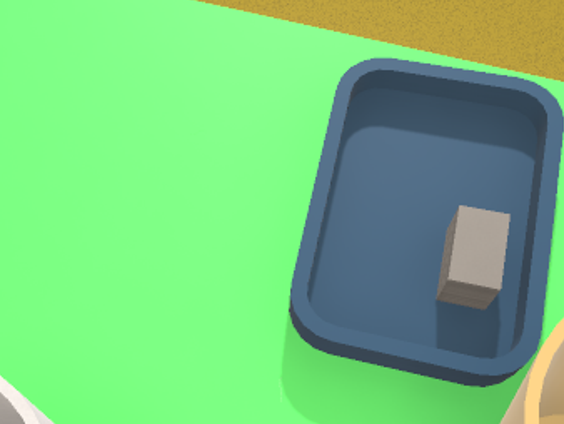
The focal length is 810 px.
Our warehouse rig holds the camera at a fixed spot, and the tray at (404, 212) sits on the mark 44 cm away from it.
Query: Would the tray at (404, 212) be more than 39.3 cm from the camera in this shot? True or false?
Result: true
